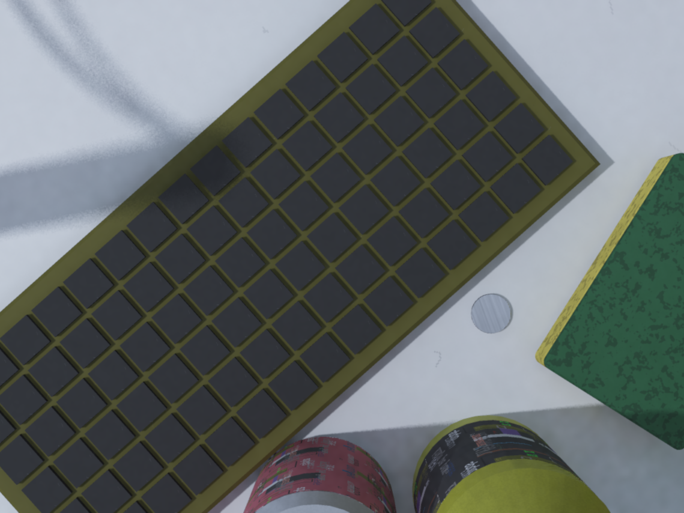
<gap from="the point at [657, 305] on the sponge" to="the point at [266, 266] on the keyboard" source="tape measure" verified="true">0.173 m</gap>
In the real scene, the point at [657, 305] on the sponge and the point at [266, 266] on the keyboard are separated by 0.173 m, point to point.
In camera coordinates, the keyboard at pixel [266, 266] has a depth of 0.513 m.
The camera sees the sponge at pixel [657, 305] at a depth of 0.495 m.
